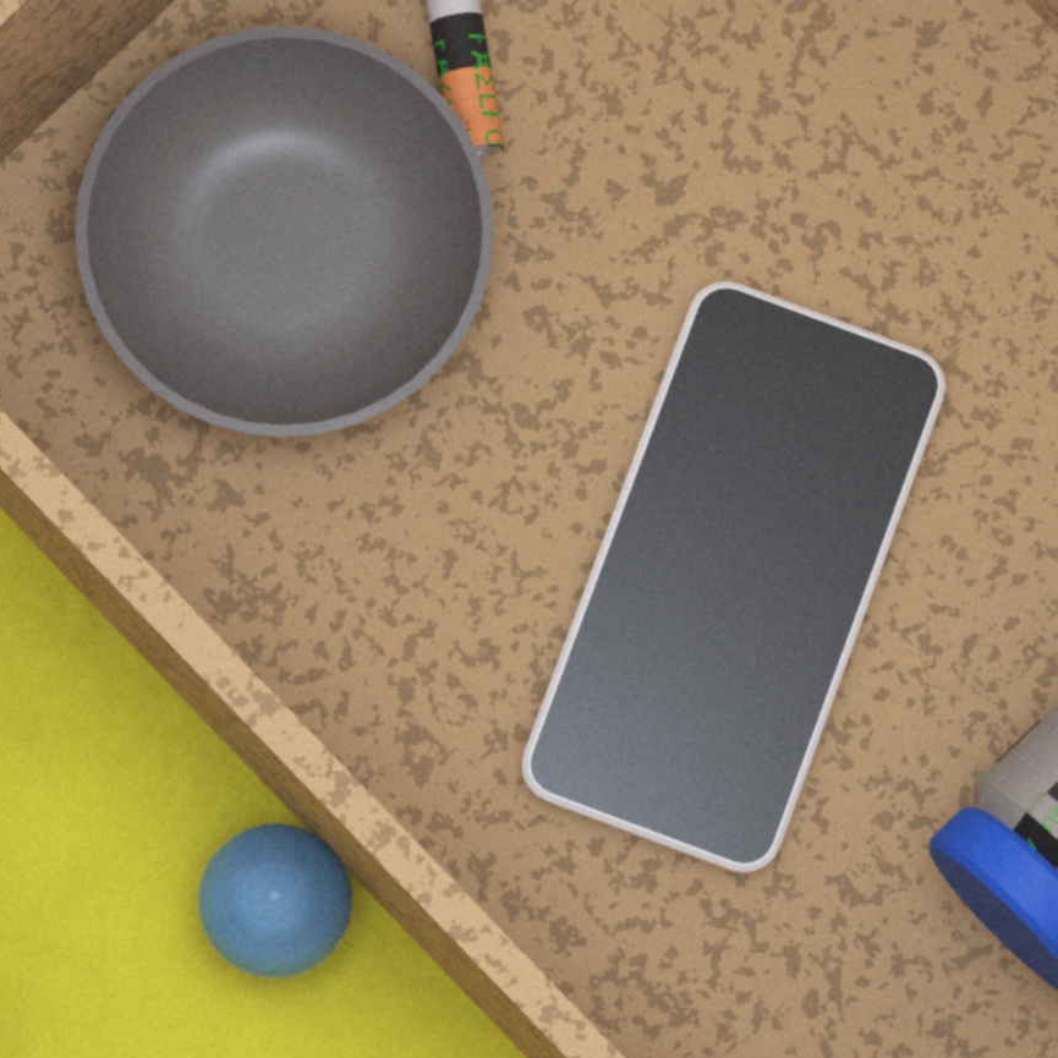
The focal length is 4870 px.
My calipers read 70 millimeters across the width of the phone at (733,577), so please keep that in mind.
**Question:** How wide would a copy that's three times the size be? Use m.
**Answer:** 0.21 meters

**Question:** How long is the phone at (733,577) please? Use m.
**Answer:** 0.15 meters

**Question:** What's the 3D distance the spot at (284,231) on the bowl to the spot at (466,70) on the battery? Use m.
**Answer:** 0.06 meters

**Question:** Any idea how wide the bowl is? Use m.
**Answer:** 0.11 meters

